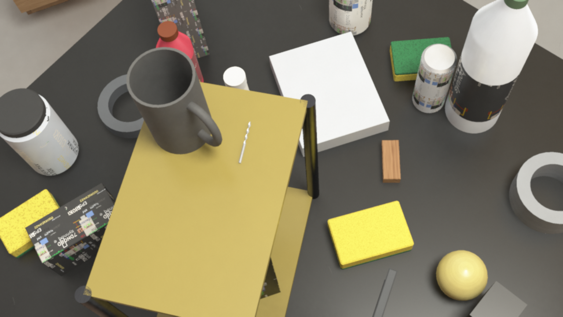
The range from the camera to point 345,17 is 45.6 inches.
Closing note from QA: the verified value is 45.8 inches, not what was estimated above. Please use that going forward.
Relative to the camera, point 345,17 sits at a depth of 45.8 inches.
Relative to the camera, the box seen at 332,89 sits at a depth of 44.7 inches.
